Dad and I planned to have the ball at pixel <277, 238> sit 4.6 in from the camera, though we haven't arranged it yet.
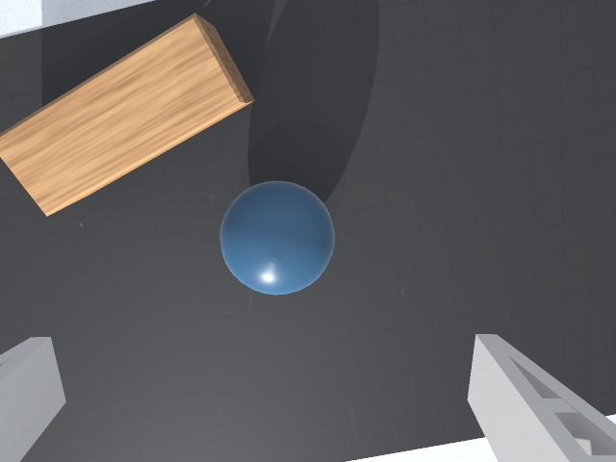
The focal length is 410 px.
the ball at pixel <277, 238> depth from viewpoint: 5.3 in.
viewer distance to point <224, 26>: 5.9 in.
